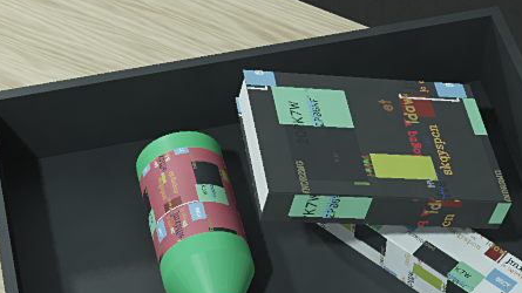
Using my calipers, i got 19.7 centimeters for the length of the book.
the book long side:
19.7 centimeters
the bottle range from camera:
108.9 centimeters
